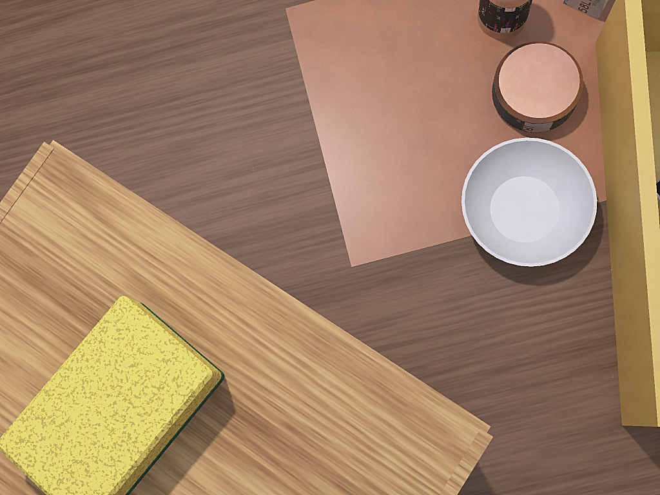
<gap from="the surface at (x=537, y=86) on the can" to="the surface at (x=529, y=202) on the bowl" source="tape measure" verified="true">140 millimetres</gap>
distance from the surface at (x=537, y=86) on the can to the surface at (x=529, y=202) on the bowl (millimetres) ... 140
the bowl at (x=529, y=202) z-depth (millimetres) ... 1035
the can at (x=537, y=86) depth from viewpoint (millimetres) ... 1022
